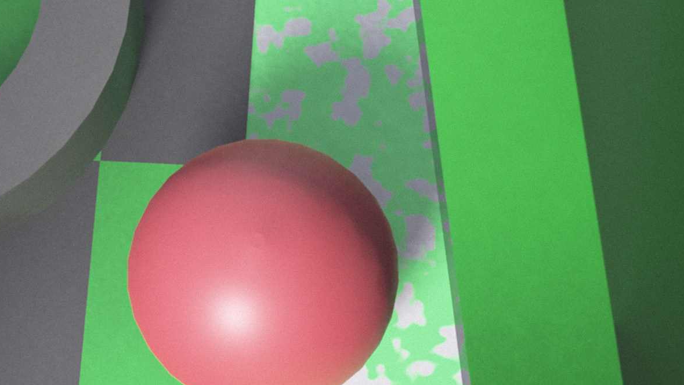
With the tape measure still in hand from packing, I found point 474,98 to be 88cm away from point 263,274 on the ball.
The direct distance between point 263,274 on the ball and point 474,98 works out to 88cm.
